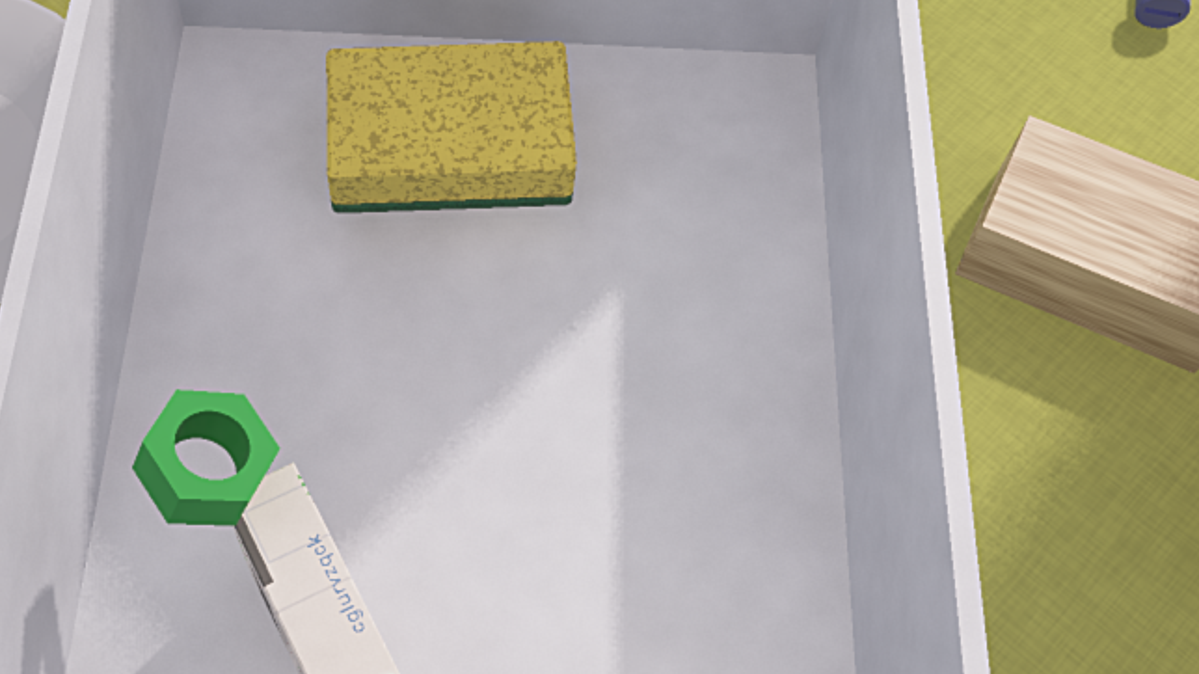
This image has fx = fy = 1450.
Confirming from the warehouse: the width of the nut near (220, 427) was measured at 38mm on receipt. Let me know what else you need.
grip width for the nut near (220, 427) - 38mm.
